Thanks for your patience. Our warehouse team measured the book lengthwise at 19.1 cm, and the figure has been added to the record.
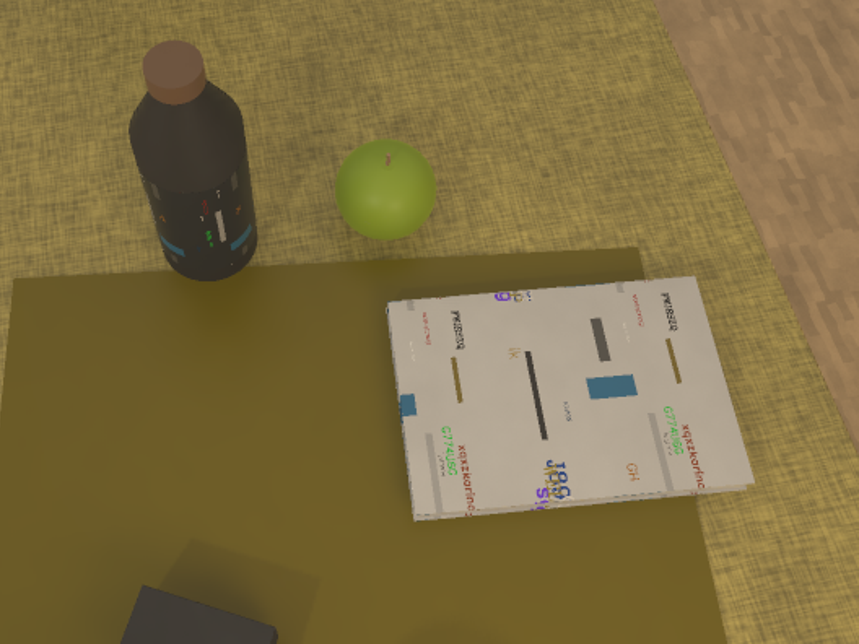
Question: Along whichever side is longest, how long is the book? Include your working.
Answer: Actual span ≈ 19.1 cm, as given
Answer: 19.1 cm
